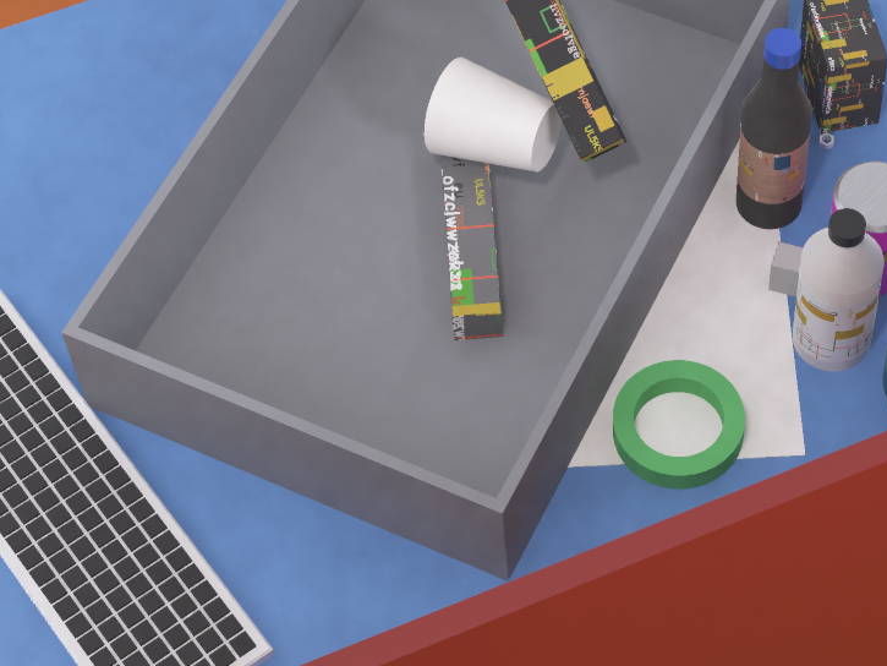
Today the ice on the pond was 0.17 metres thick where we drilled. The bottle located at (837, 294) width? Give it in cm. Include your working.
Distance: about 199.7 cm
Edges: (798, 284), (877, 295)
Size in pixels = sqrt((877 - 798)^2 + (295 - 284)^2) = 80 px
Focal length: about 2410 px
Actual size = distance * size in pixels / focal length = 199.7 * 80 / 2410 = 6.6 cm
